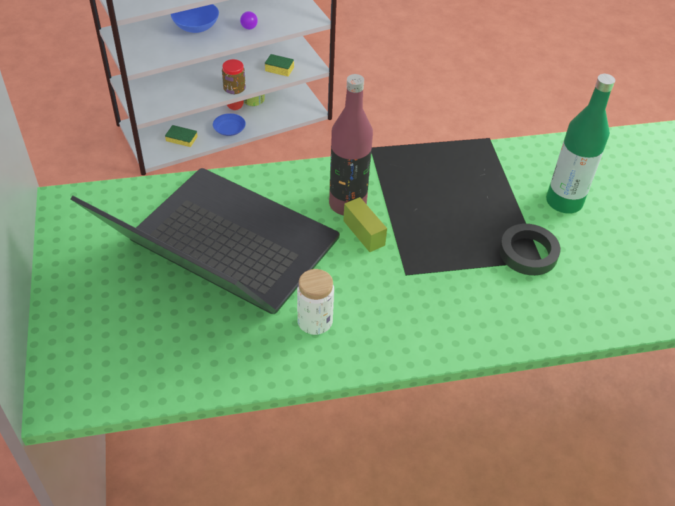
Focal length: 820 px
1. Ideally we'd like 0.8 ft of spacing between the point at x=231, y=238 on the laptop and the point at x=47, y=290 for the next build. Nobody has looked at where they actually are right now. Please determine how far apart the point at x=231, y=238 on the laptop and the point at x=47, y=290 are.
1.1 ft.
